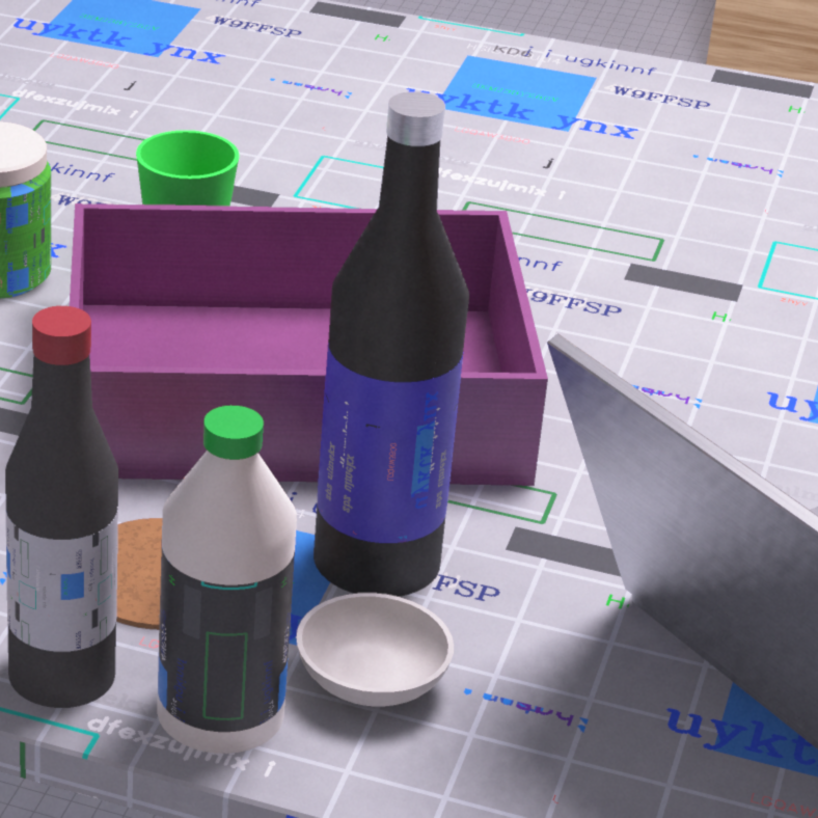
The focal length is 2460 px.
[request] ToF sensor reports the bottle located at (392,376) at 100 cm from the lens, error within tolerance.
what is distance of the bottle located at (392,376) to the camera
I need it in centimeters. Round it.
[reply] I'll go with the given 100 cm.
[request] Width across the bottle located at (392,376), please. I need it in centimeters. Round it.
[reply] 6 cm
